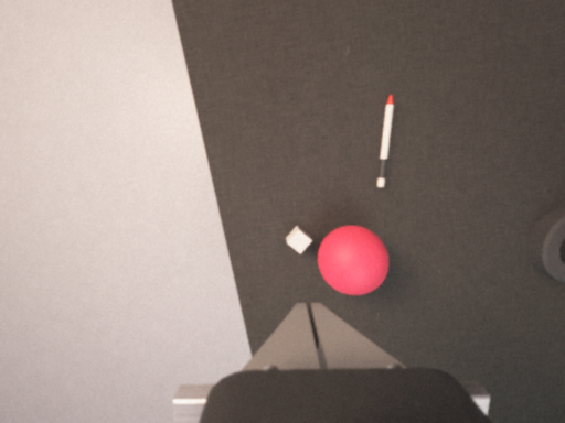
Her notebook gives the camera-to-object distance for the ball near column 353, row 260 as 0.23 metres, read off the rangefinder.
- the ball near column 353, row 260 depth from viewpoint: 0.23 metres
